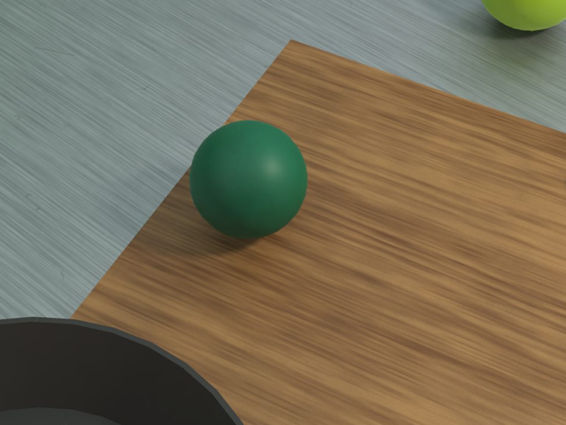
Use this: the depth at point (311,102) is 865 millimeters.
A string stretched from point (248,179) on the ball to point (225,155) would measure 23 millimeters.
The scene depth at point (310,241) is 773 millimeters.
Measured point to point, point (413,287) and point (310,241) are 81 millimeters apart.
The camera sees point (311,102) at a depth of 865 millimeters.
